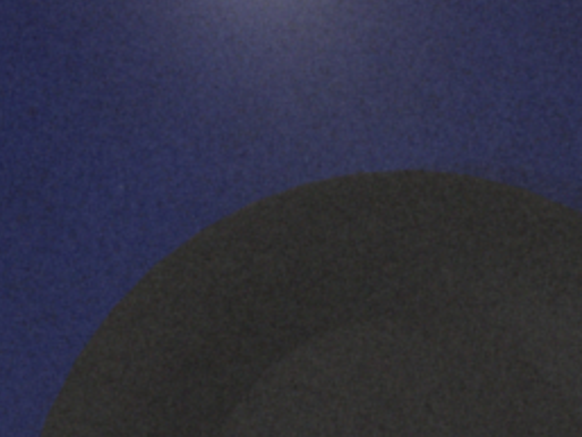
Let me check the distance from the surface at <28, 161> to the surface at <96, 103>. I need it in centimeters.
about 3.7 centimeters
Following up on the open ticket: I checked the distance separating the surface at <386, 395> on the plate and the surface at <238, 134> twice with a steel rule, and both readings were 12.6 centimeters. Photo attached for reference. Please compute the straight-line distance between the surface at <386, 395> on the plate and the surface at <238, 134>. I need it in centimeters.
12.6 centimeters
